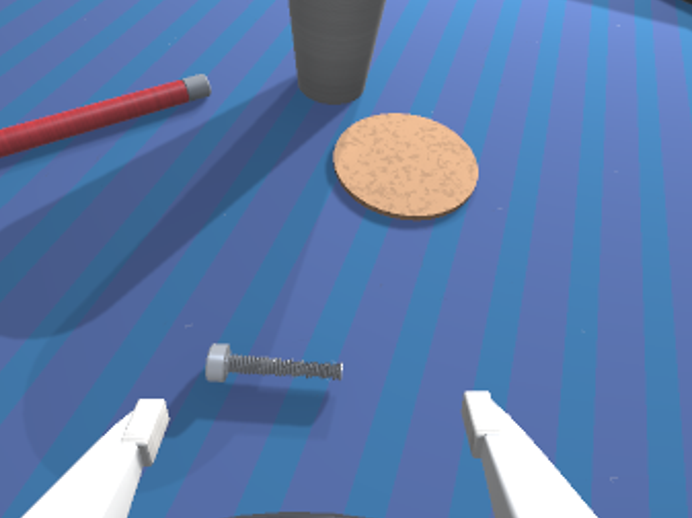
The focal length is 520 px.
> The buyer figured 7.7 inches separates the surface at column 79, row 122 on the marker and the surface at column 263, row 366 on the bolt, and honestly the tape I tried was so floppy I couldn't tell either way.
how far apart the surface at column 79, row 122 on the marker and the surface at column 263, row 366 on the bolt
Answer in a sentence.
Measured point to point, the surface at column 79, row 122 on the marker and the surface at column 263, row 366 on the bolt are 7.3 inches apart.
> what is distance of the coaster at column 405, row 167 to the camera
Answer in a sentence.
The camera sees the coaster at column 405, row 167 at a depth of 11.8 inches.
